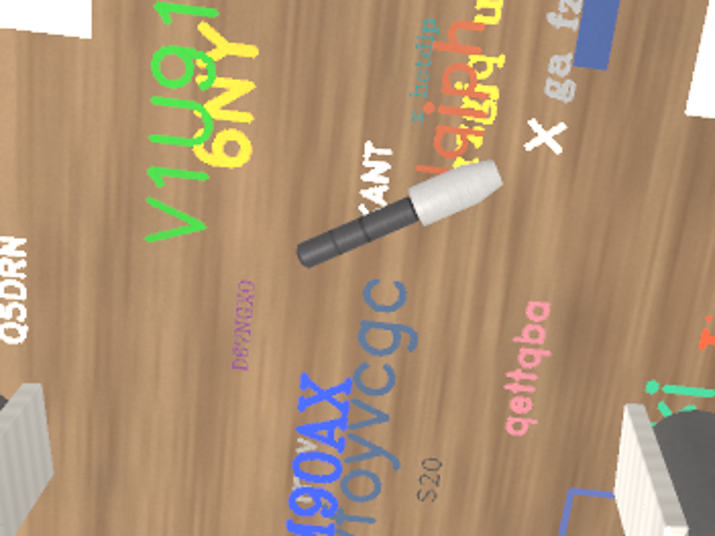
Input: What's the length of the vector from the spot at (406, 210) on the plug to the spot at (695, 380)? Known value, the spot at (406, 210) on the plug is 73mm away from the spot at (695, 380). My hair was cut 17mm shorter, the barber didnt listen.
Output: From the spot at (406, 210) on the plug to the spot at (695, 380) it is 73mm.
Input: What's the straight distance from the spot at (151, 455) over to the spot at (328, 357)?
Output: The Euclidean distance from the spot at (151, 455) to the spot at (328, 357) measures 45mm.
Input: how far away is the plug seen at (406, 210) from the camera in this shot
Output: The z-distance from the camera to the plug seen at (406, 210) is 187mm.
